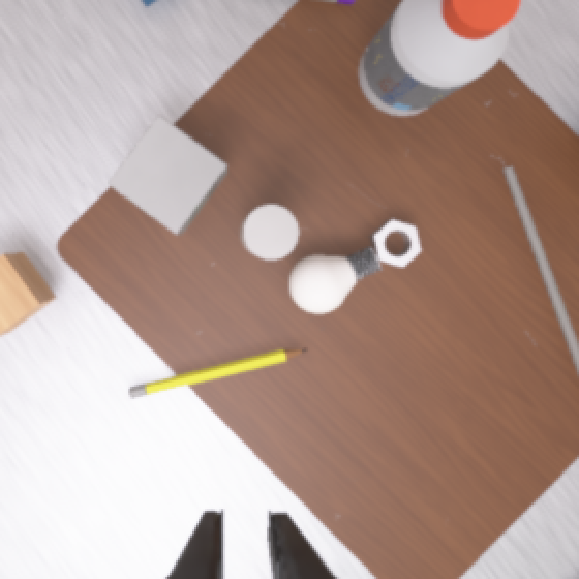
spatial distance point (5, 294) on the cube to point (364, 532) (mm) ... 265
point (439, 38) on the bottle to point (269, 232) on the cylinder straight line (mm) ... 125
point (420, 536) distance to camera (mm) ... 407
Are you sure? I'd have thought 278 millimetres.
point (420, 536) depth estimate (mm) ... 407
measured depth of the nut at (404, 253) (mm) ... 382
